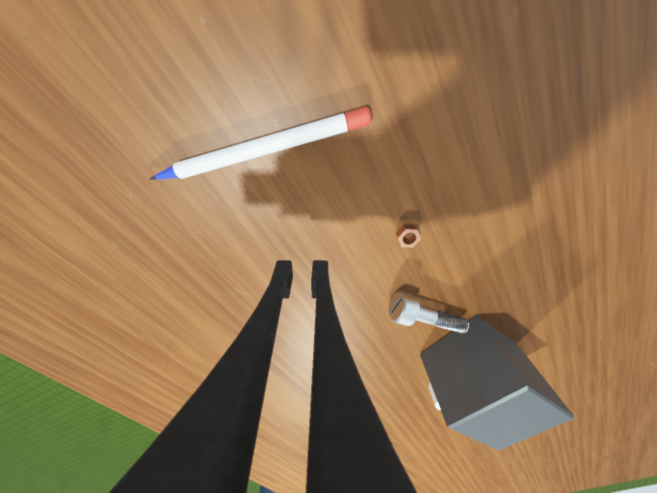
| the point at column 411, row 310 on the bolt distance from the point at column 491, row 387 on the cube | 0.071 m |
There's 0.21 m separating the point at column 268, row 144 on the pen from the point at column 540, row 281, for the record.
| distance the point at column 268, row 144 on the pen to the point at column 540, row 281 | 0.21 m |
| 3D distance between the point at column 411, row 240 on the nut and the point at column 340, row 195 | 0.054 m |
